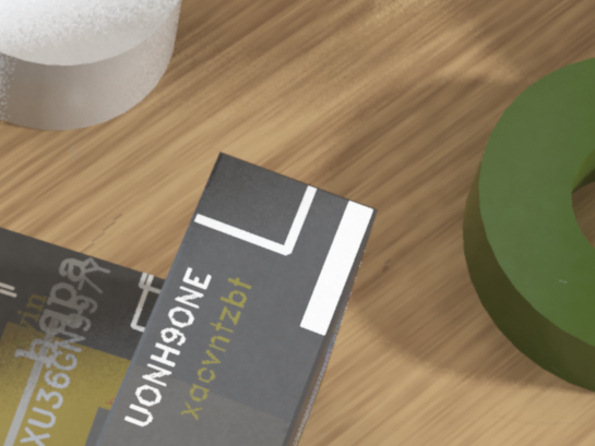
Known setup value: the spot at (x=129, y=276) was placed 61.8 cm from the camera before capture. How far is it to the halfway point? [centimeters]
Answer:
It works out to 30.9 cm.
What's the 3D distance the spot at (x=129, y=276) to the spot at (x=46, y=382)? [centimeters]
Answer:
A straight line from the spot at (x=129, y=276) to the spot at (x=46, y=382) would be 3.1 cm long.
